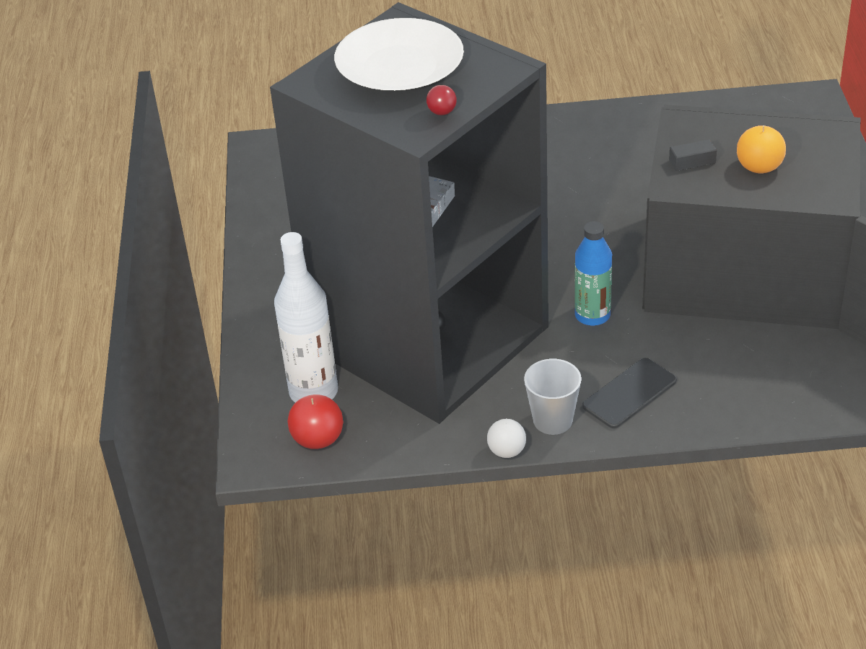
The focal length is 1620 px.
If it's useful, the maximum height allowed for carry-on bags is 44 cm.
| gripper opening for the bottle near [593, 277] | 6 cm. |
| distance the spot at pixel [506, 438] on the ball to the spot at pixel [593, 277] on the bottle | 32 cm. |
